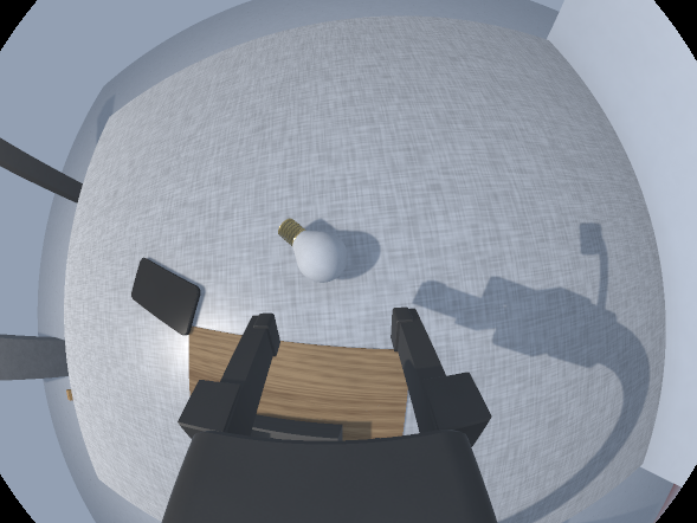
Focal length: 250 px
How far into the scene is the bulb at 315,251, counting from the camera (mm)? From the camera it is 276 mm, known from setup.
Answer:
276 mm
